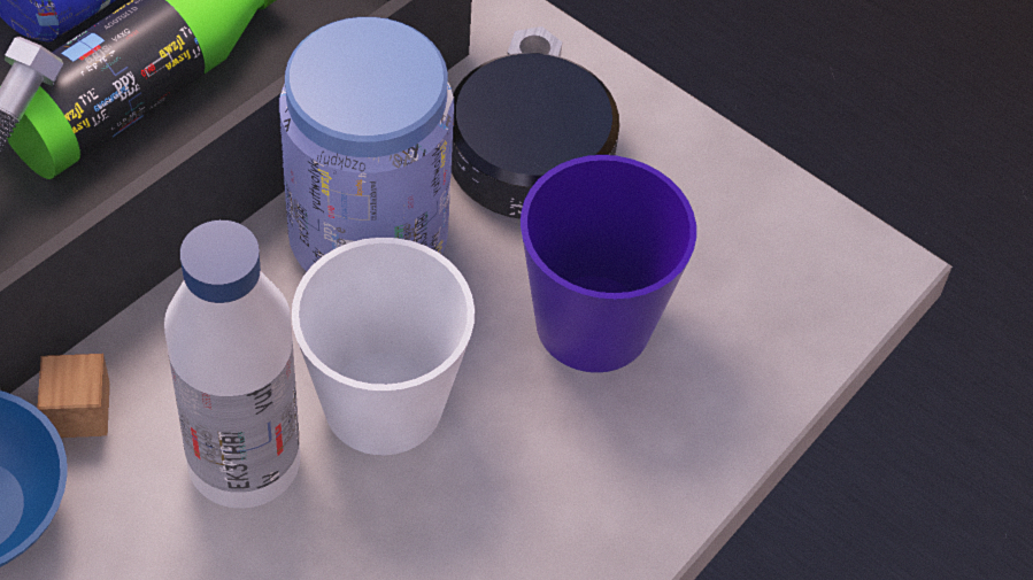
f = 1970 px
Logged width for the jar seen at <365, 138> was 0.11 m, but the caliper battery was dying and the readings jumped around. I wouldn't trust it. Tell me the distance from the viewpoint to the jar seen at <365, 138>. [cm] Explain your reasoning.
Physical size ≈ 7.4 cm
Edges: (283, 147), (451, 136)
Apparent size = √((451 - 283)² + (147 - 136)²) = 168 px
Distance from the camera = focal length × physical size / apparent size = 1970 × 7.4 / 168 = 86.8 cm
